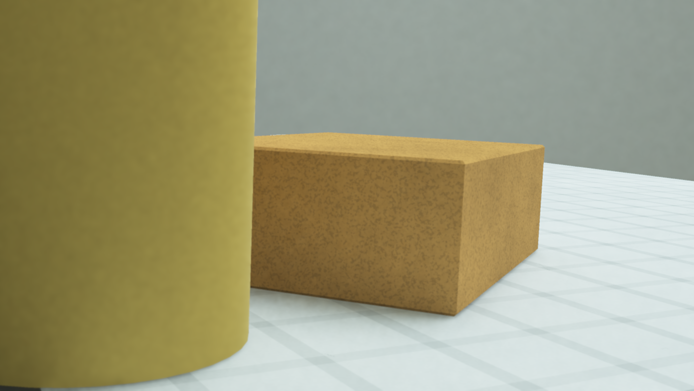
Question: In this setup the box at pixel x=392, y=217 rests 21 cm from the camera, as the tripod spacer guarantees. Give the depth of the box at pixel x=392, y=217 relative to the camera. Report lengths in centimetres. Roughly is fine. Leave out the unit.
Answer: 21

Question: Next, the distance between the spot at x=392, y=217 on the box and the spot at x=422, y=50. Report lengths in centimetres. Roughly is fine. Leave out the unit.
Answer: 321

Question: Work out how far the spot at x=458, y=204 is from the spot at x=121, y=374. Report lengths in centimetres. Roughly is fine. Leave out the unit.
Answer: 9

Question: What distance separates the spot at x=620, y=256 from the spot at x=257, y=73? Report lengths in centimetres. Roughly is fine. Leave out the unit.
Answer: 314

